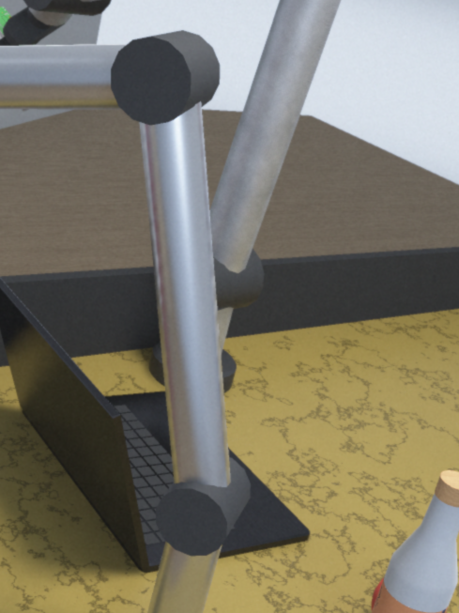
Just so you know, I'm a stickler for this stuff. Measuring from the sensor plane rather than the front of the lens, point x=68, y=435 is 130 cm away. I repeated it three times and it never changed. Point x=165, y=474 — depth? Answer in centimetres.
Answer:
141 cm.
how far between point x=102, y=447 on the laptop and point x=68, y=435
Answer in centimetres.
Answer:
14 cm.
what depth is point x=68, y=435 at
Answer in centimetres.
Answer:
130 cm.
